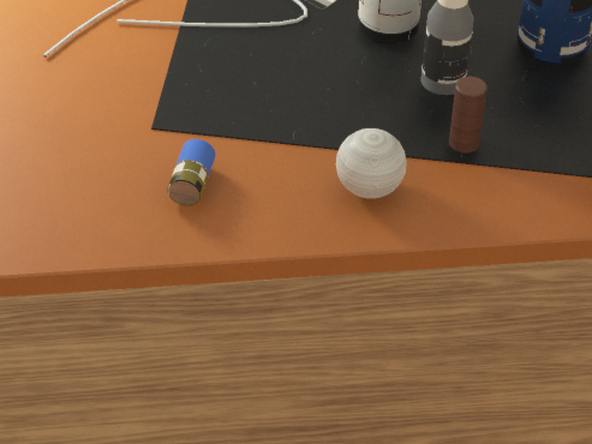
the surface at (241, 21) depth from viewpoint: 7 feet
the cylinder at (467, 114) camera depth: 6 feet
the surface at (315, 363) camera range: 9 feet
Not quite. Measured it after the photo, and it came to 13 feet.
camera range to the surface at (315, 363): 13 feet
